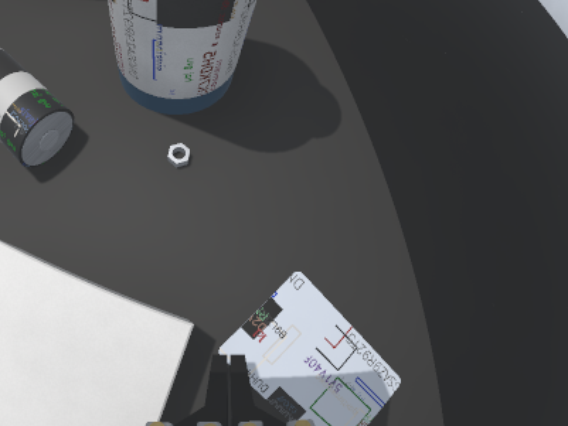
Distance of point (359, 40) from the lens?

The camera sees point (359, 40) at a depth of 22.5 centimeters.

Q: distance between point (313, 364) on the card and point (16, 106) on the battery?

The direct distance between point (313, 364) on the card and point (16, 106) on the battery works out to 17.6 centimeters.

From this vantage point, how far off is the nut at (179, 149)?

The camera sees the nut at (179, 149) at a depth of 16.1 centimeters.

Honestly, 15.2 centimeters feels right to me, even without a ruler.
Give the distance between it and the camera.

Along the camera's viewing axis, the nut at (179, 149) is 16.1 centimeters out.

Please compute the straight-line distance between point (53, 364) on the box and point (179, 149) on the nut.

Between point (53, 364) on the box and point (179, 149) on the nut, the distance is 11 centimeters.

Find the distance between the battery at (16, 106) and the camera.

The range from the camera to the battery at (16, 106) is 11.2 centimeters.

